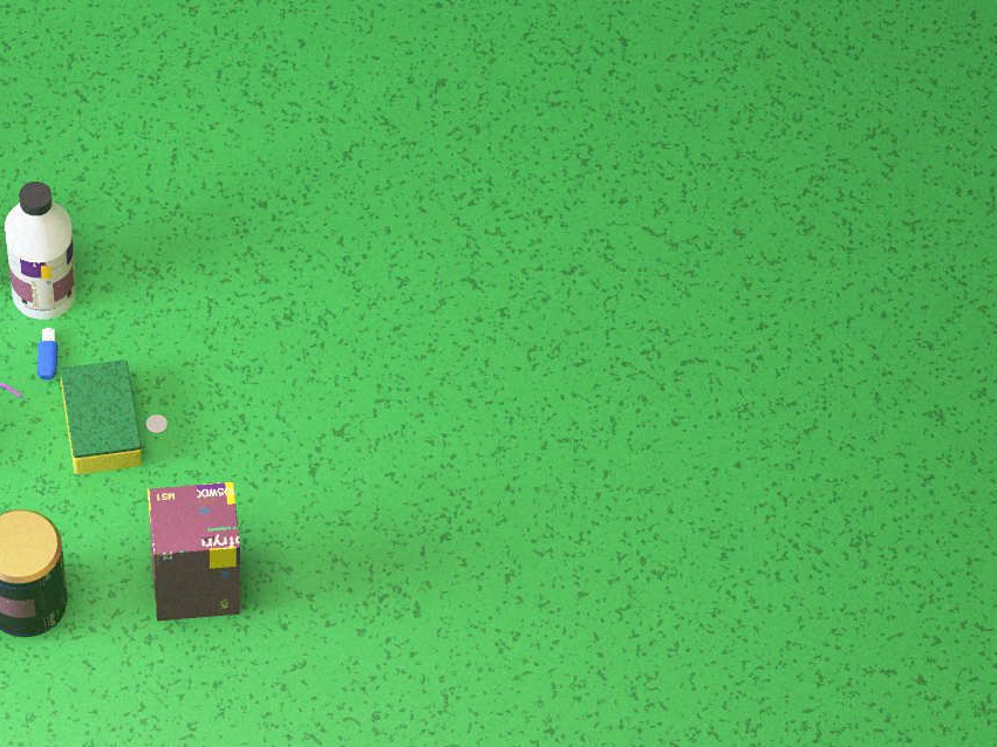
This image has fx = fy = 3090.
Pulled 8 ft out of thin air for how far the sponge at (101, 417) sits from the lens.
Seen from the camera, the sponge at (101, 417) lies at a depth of 9 ft.
